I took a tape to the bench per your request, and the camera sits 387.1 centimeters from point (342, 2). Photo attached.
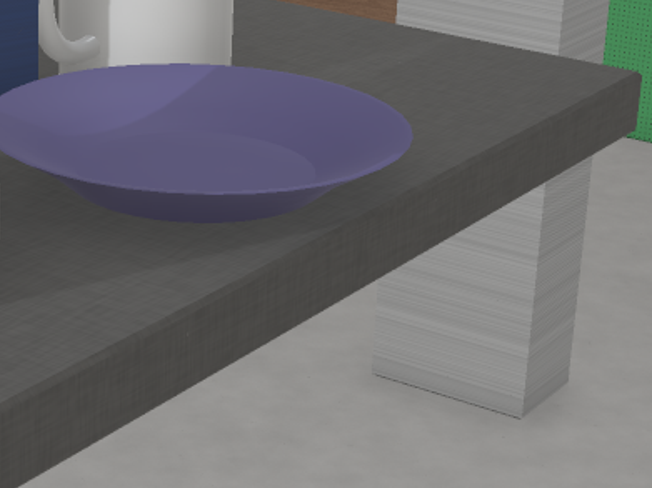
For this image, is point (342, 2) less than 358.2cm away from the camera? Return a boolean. false
